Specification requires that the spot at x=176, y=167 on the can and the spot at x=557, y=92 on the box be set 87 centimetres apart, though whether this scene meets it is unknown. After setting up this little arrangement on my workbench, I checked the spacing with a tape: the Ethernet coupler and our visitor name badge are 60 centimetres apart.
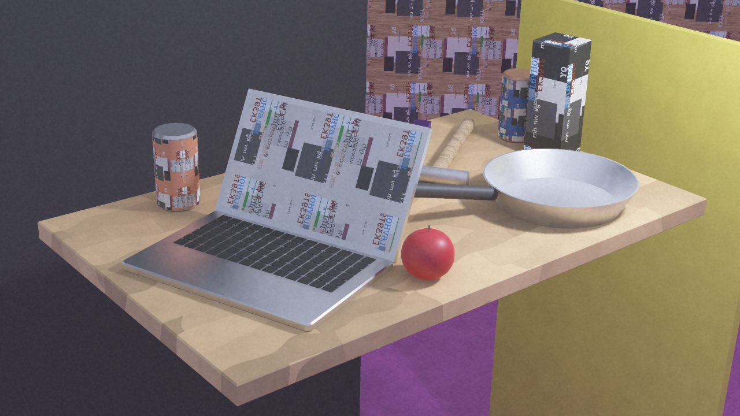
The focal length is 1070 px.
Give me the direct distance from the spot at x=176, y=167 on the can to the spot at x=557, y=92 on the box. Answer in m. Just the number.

0.65

